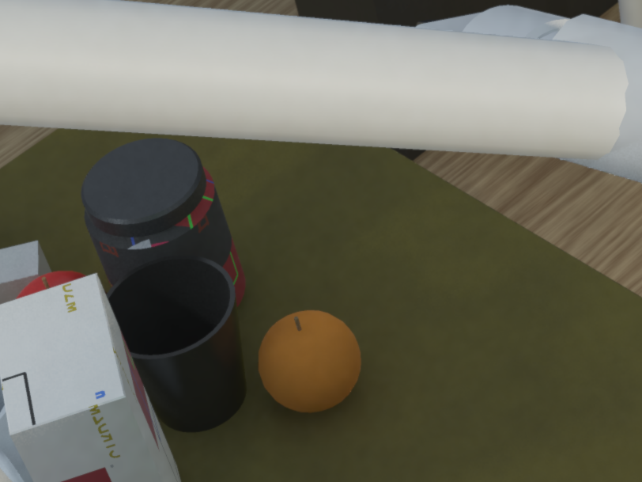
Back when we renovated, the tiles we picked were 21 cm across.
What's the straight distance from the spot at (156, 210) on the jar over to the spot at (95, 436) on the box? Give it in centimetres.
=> 20.9 cm
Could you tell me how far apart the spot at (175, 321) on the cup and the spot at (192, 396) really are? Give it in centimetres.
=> 6.6 cm
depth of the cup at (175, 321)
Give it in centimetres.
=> 112.6 cm
